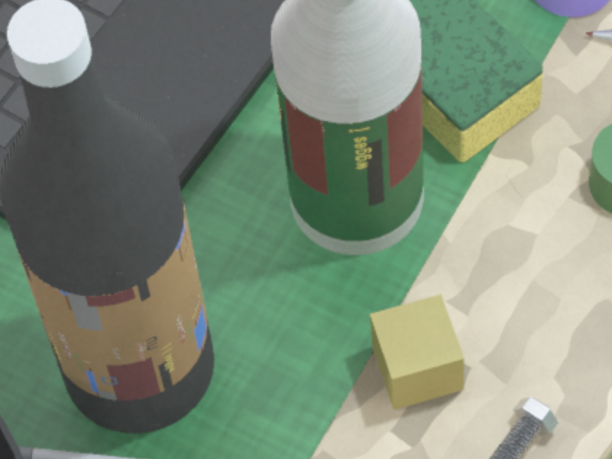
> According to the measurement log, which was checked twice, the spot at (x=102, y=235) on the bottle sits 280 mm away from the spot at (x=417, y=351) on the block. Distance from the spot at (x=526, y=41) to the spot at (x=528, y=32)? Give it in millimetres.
about 8 mm
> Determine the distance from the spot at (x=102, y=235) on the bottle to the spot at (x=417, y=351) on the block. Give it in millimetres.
280 mm
